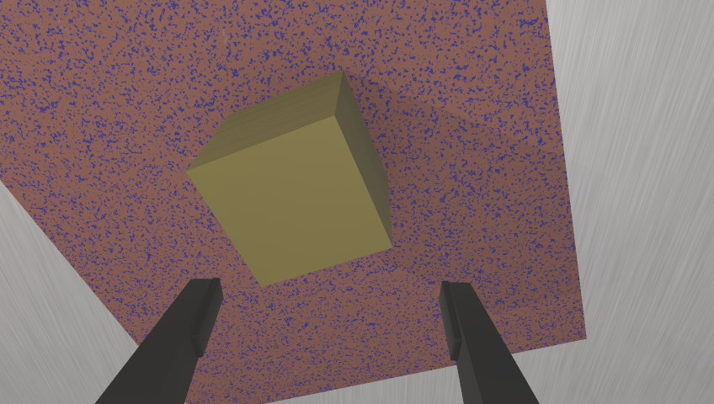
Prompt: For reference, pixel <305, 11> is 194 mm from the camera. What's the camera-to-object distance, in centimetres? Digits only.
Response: 19.4

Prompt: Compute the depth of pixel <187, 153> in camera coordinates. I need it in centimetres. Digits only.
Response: 23

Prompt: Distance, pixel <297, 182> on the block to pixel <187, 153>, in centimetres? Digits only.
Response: 9

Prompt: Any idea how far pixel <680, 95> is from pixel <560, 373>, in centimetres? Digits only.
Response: 19.2

